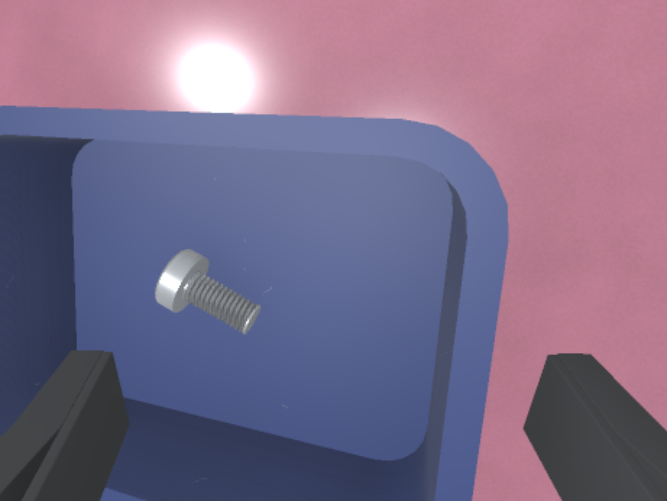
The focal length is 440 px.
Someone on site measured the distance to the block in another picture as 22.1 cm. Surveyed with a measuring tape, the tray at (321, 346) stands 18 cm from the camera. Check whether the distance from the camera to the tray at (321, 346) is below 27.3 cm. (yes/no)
Yes

